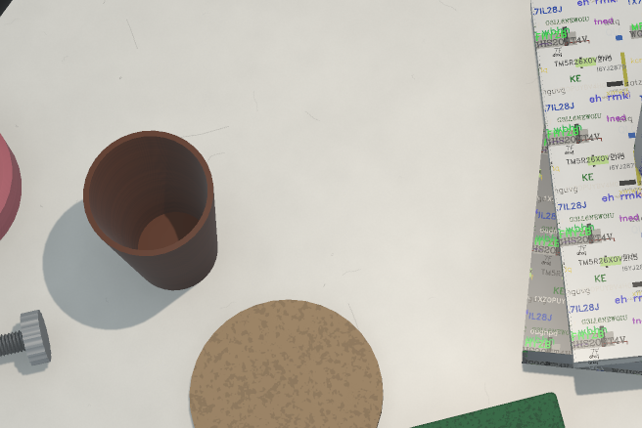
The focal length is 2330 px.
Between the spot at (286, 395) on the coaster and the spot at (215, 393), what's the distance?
0.04 m.
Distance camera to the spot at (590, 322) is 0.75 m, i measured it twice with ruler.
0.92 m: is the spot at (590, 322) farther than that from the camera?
No.
